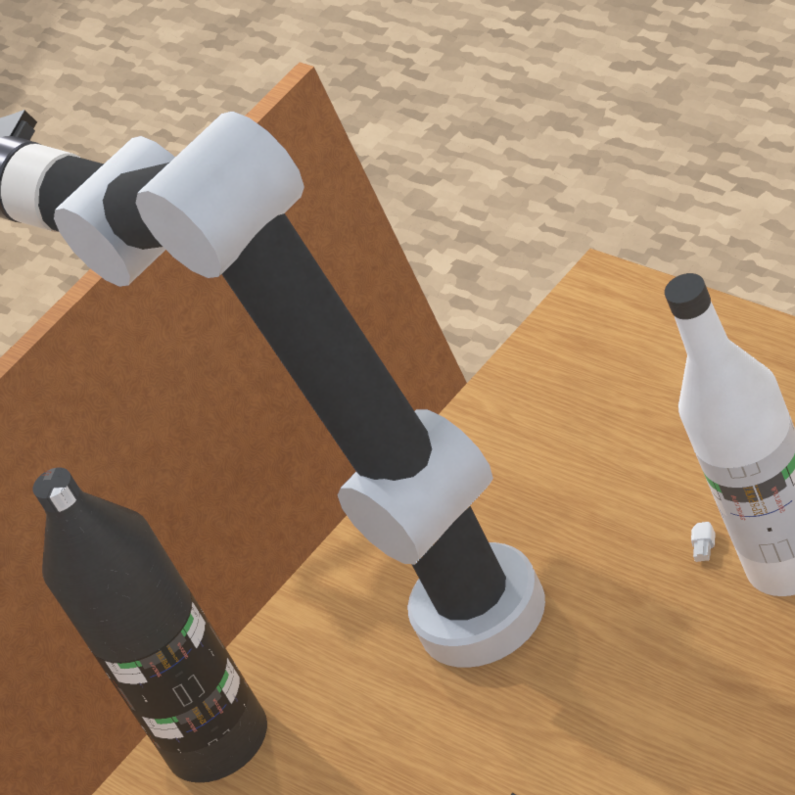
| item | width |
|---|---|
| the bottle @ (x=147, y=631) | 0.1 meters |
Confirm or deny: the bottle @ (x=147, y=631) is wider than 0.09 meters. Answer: Yes
